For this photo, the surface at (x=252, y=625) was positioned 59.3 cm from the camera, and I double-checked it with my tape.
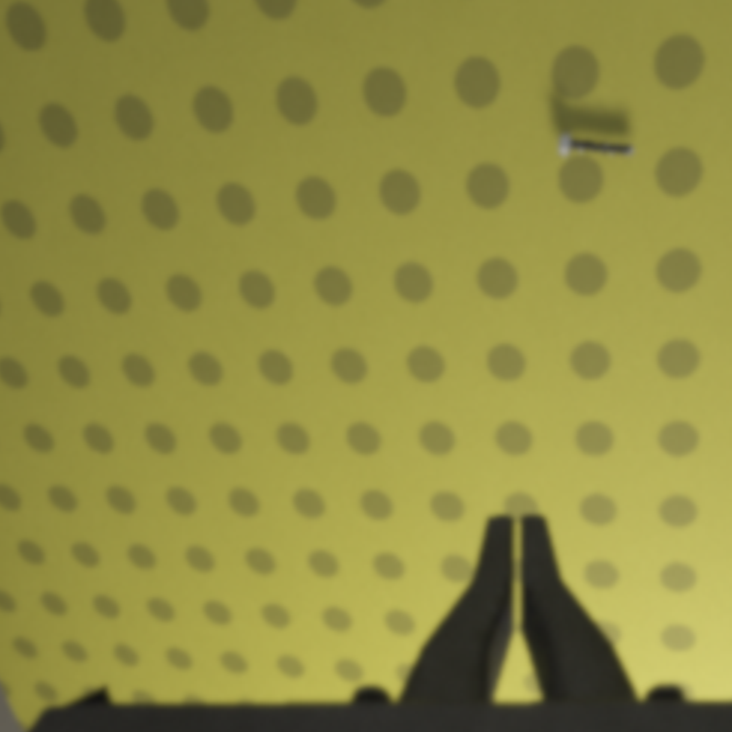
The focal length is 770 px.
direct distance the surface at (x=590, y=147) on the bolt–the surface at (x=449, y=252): 9.4 cm
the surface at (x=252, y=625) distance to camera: 59.3 cm
